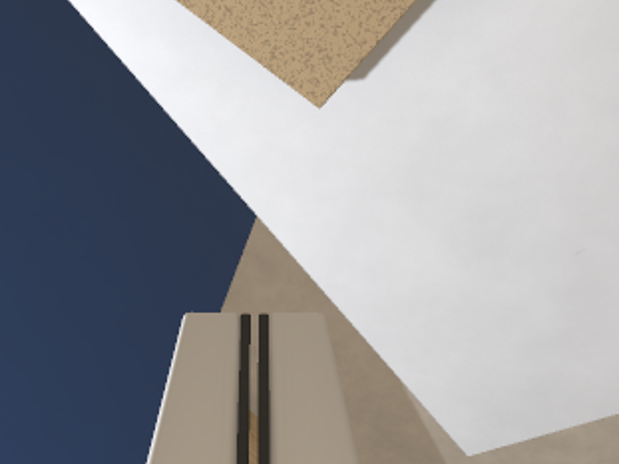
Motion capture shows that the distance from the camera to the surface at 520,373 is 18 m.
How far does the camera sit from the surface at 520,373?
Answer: It looks closer to 17.6 inches, so I'd double-check that 18 m.
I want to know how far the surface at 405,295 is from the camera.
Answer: approximately 16.8 inches
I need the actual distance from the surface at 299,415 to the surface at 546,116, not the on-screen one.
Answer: approximately 11.8 inches
